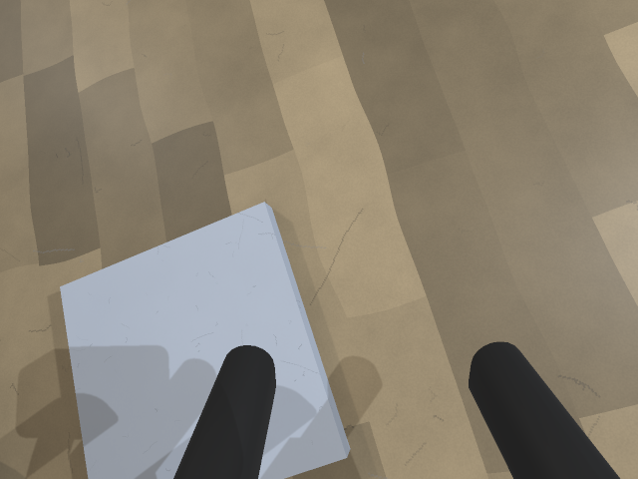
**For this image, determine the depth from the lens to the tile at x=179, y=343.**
6.3 inches

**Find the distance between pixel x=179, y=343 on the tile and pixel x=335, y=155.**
4.4 inches

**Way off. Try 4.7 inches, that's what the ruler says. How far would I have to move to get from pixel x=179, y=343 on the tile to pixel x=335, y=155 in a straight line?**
4.7 inches

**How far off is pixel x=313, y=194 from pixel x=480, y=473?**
5.6 inches

